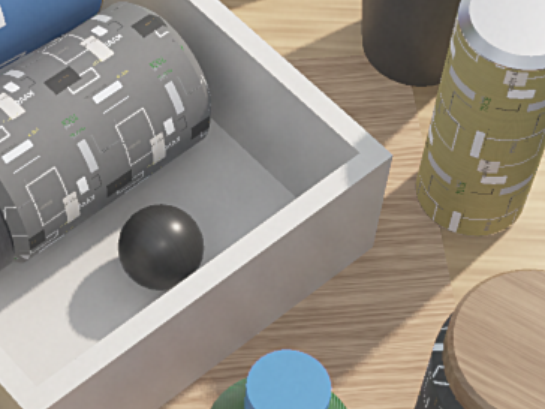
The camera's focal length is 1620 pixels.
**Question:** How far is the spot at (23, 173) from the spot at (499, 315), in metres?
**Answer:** roughly 0.22 m

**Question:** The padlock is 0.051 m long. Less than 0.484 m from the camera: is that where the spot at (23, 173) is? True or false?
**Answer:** false

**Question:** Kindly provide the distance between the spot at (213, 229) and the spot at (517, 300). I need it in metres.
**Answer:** roughly 0.198 m

